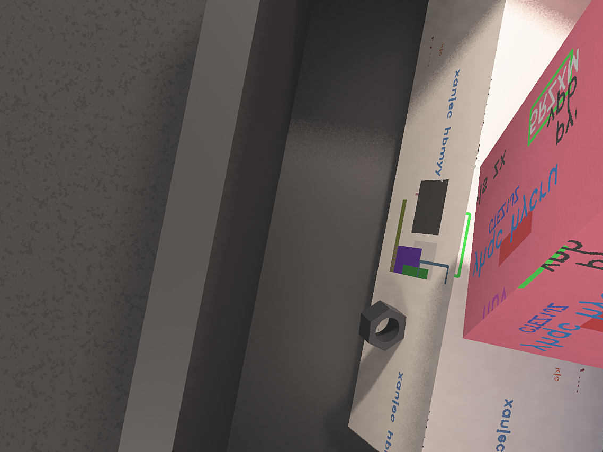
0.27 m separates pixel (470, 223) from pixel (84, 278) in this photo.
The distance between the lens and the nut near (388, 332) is 0.419 m.
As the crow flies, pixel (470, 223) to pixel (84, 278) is 0.27 m.
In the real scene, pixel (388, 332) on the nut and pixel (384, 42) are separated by 0.202 m, point to point.
